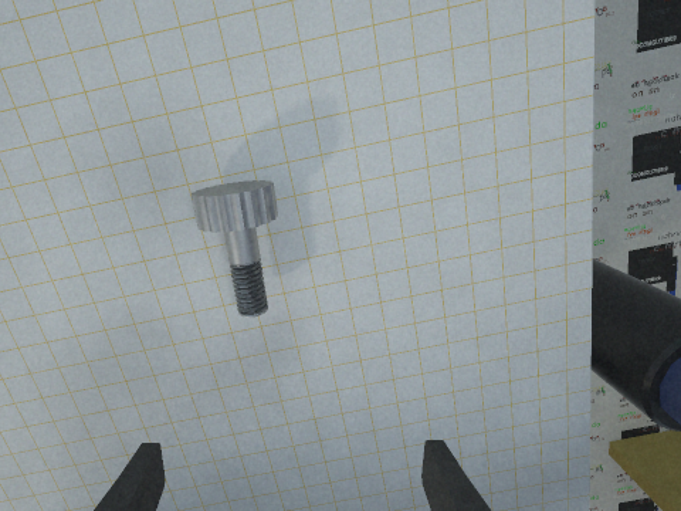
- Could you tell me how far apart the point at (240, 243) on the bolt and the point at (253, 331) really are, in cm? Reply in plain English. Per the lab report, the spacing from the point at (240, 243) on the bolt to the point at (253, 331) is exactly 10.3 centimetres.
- The vector from the point at (240, 243) on the bolt to the point at (253, 331) has a length of 10.3 centimetres.
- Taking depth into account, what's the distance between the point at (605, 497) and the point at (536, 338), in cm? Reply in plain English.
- The vector from the point at (605, 497) to the point at (536, 338) has a length of 176.8 centimetres.
